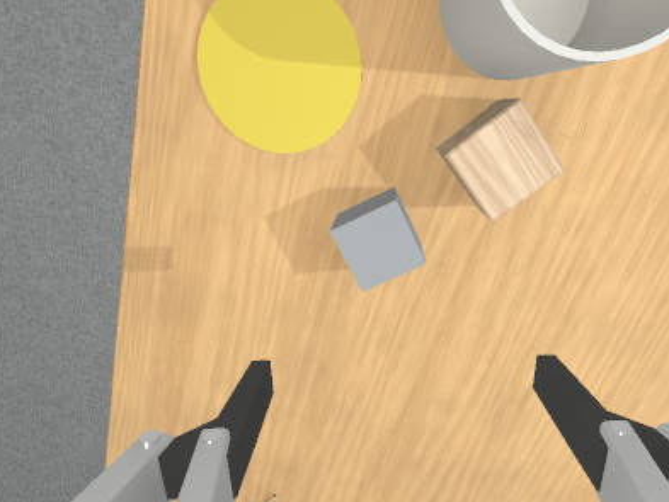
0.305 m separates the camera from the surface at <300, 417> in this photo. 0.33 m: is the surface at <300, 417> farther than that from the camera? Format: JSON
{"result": false}
